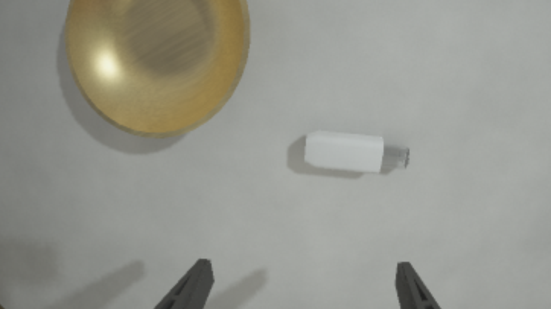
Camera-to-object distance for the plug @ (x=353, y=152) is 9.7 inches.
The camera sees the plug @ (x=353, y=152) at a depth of 9.7 inches.
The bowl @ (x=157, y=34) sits 9.7 inches from the camera.
